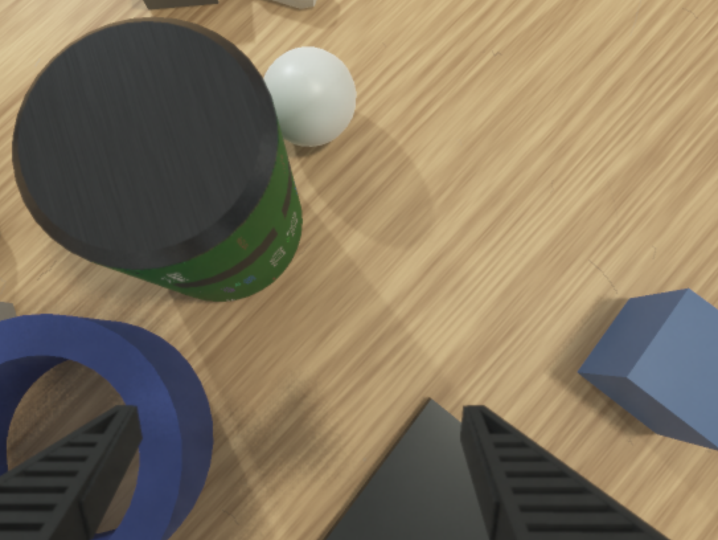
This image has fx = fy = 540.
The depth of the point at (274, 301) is 0.247 m.
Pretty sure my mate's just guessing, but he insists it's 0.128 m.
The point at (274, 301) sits 0.247 m from the camera.
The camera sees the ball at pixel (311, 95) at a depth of 0.219 m.
